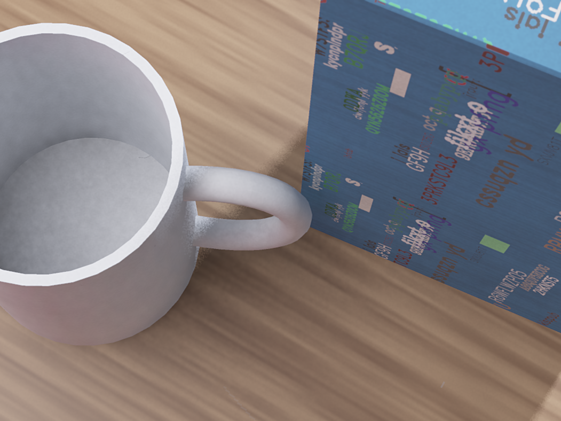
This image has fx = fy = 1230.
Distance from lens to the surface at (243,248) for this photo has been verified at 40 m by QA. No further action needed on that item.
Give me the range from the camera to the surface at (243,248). 40 m can't be right. It looks like about 39.5 cm.
